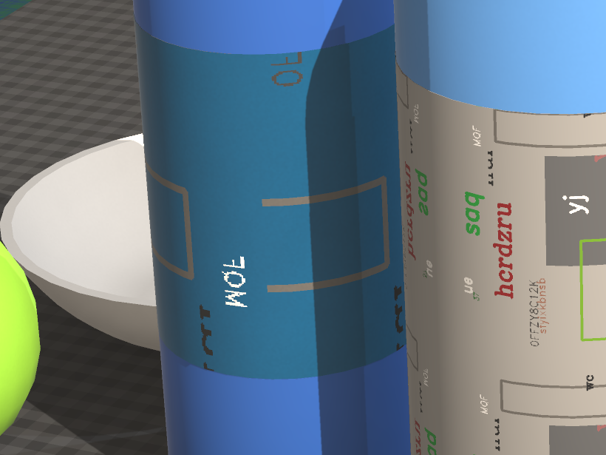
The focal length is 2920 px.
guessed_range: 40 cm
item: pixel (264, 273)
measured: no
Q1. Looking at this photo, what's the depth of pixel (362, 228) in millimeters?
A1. 623mm

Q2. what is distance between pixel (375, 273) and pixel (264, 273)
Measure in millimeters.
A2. 25mm

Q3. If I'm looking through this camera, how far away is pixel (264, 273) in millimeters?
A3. 621mm

